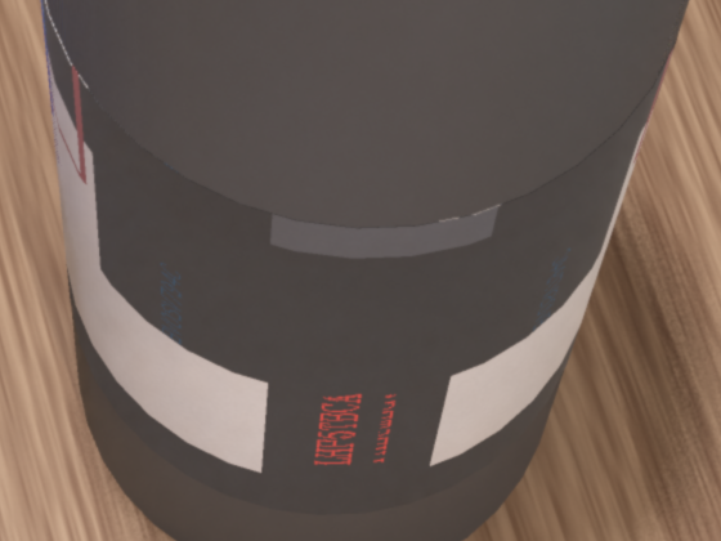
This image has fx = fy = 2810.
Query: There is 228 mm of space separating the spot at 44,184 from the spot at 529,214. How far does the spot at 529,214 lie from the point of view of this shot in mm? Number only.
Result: 469
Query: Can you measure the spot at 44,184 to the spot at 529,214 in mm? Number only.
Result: 228
